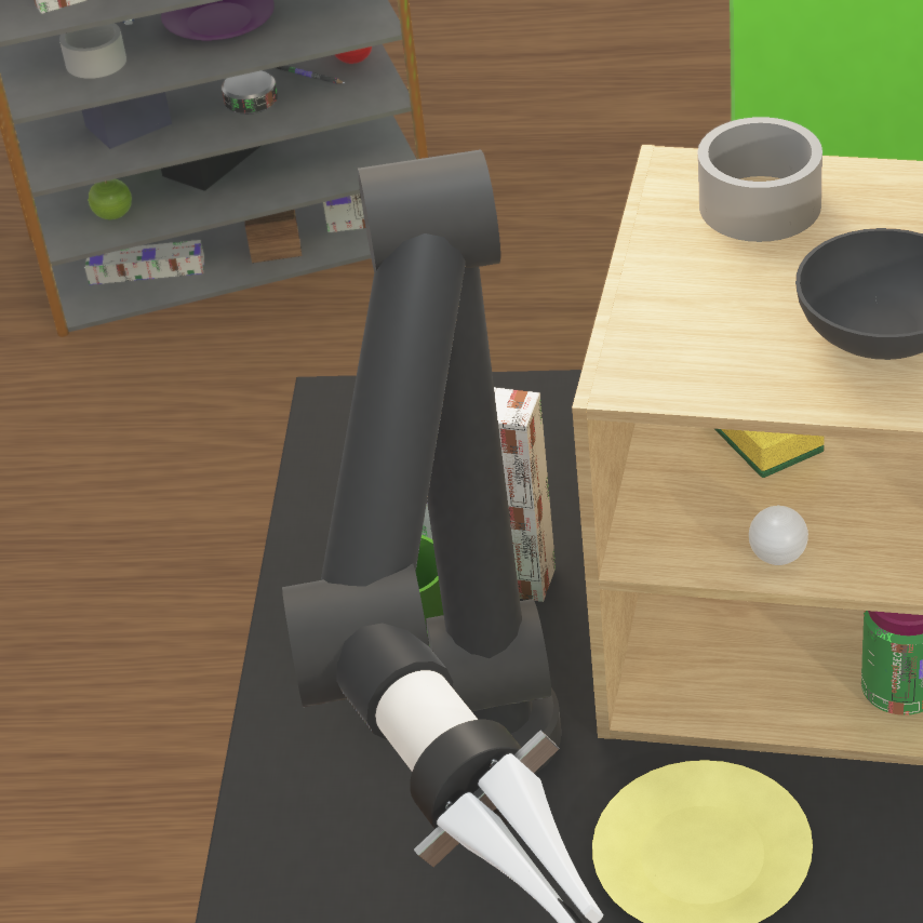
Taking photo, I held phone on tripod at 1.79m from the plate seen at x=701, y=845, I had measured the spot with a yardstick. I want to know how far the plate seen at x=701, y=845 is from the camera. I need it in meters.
1.79 m.

